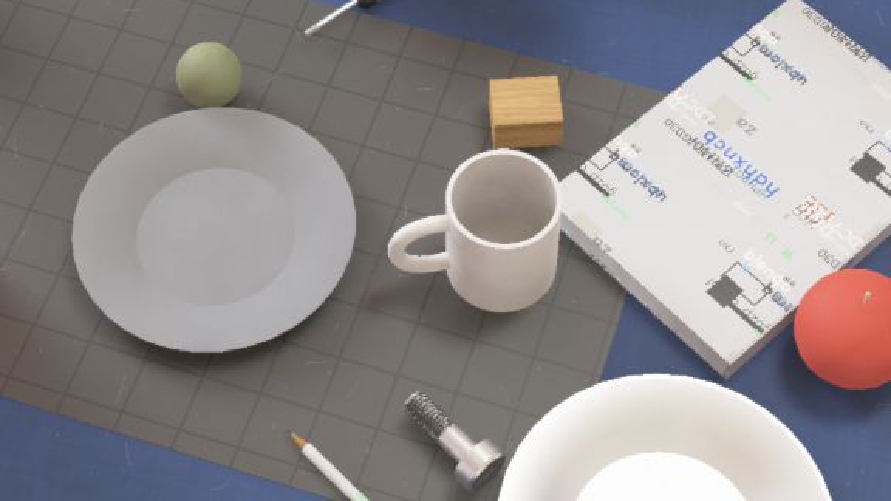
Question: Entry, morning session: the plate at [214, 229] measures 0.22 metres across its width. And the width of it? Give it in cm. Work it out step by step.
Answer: Physical size ≈ 22.0 cm (your figure)
So the width is 22.0 cm.
